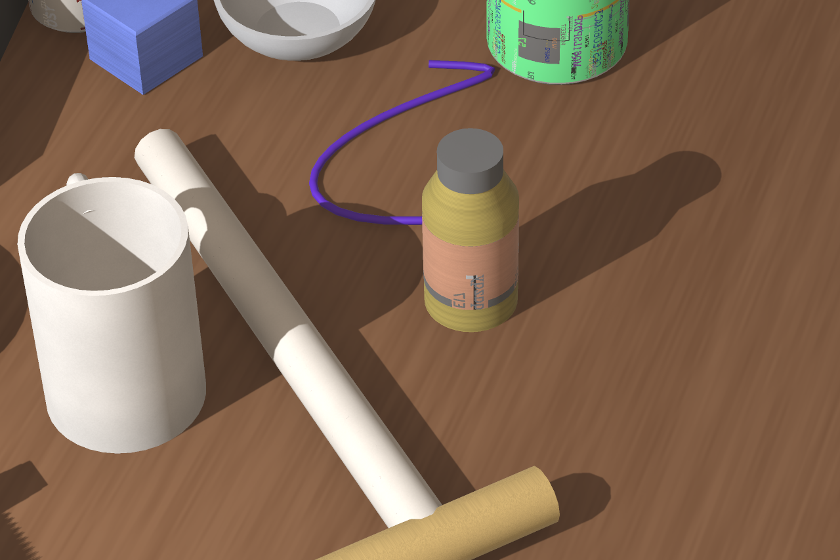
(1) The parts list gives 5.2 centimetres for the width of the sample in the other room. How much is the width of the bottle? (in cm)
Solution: Approx. 4.4 centimetres.
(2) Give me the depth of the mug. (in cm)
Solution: Approx. 111.4 centimetres.
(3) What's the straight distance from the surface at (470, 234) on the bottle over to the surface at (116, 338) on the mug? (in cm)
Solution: Approx. 17 centimetres.
